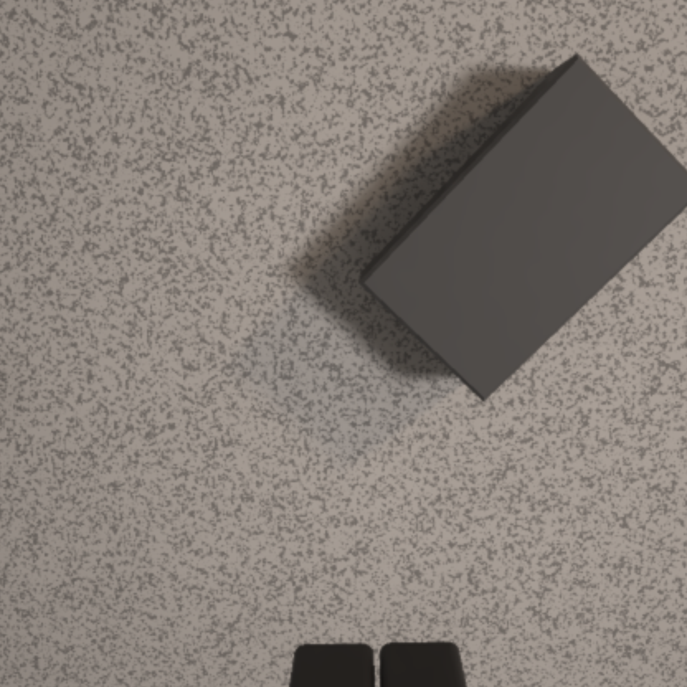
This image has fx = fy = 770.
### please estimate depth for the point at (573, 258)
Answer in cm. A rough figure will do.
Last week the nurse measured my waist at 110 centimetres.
23 centimetres.

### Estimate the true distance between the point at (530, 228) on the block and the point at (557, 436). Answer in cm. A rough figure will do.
9 centimetres.

